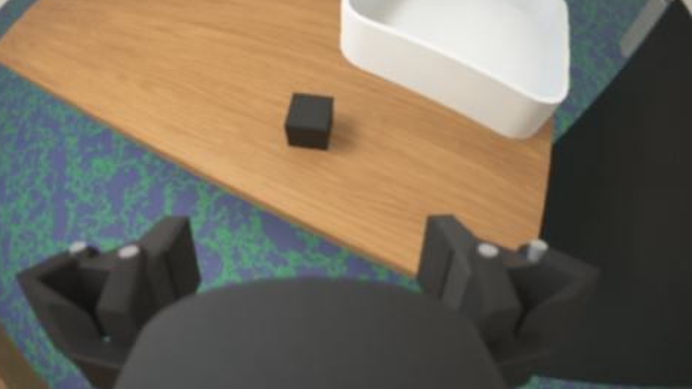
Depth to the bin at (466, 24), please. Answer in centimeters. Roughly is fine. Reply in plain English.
42 centimetres from the camera.
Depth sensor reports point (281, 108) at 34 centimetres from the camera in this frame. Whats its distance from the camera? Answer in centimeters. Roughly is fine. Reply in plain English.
The depth is 34 centimetres.
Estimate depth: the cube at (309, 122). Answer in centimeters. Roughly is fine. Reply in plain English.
The camera is 29 centimetres from the cube at (309, 122).
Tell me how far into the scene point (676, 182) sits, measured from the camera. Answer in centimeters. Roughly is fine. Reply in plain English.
41 centimetres.
